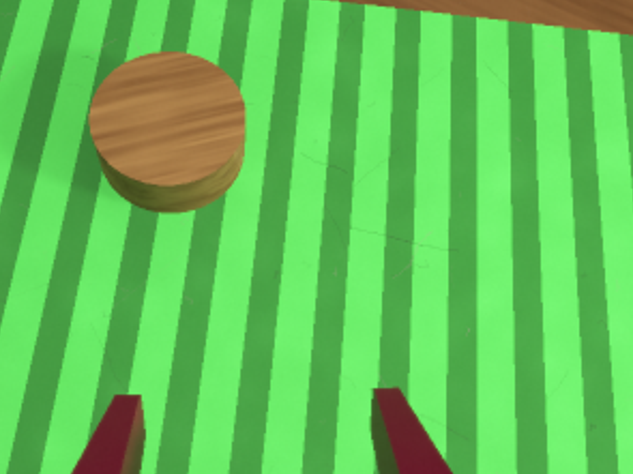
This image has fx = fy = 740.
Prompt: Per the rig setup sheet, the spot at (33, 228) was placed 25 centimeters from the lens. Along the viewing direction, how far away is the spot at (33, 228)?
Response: 25 centimeters

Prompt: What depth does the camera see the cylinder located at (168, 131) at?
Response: 24.7 centimeters

